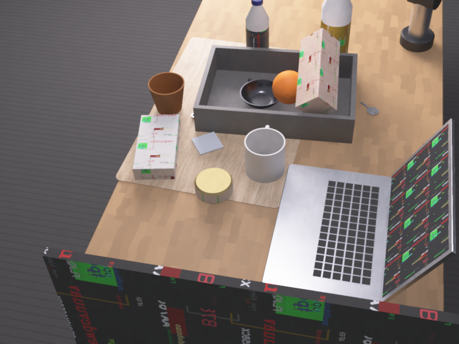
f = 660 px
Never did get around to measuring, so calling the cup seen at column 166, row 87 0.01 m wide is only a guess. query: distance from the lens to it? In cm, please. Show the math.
Actual span ≈ 7.9 cm
Edges: (150, 93), (183, 93)
Span in pixels = 183 − 150 = 33 px
Depth = focal length × actual span / span in pixels = 660 × 7.9 / 33 = 158.0 cm
